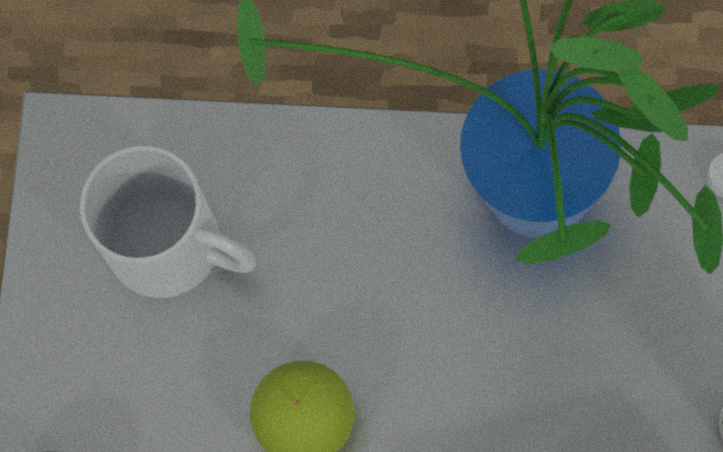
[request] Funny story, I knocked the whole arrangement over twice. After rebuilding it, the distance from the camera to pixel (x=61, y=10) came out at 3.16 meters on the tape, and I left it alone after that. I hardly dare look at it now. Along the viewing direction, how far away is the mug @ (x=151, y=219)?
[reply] 1.87 meters
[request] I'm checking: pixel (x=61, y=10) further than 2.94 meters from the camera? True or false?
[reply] true
